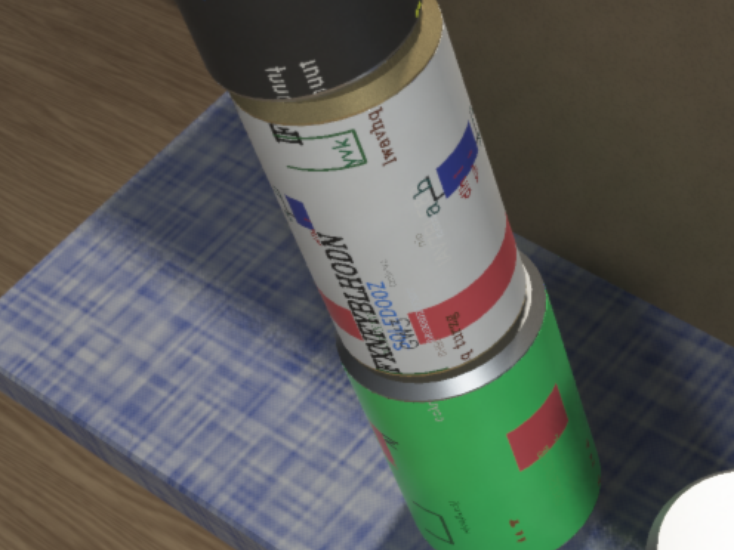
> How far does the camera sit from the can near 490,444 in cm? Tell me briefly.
It's 57.3 centimeters away.
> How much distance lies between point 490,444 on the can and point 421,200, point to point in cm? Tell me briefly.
11.1 centimeters
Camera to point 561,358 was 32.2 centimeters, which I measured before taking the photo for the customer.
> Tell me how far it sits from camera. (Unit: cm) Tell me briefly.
That's 32.2 centimeters.
